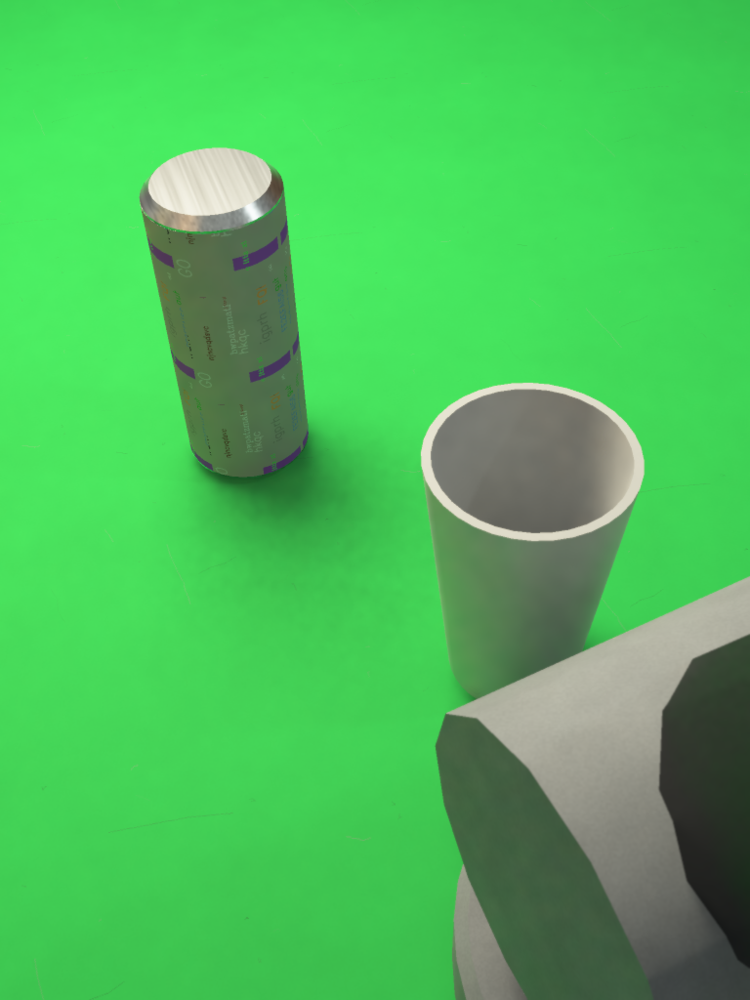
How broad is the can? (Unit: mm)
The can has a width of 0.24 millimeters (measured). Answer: I think there's been a mix-up: it looks like 51 millimeters, not 0.24 millimeters.
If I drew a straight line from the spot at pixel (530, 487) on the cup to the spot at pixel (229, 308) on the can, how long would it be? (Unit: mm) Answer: Around 131 millimeters
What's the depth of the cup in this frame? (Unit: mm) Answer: Around 408 millimeters
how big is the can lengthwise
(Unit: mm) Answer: Around 138 millimeters
